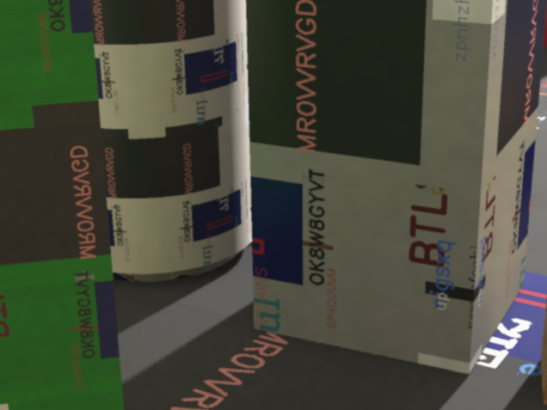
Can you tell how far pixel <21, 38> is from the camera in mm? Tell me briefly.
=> The camera sees pixel <21, 38> at a depth of 203 mm.
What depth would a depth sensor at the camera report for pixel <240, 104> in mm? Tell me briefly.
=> The camera sees pixel <240, 104> at a depth of 416 mm.
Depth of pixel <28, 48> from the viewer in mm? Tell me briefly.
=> The camera is separated from pixel <28, 48> by 204 mm.
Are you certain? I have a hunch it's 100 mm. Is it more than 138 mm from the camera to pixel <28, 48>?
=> Yes.
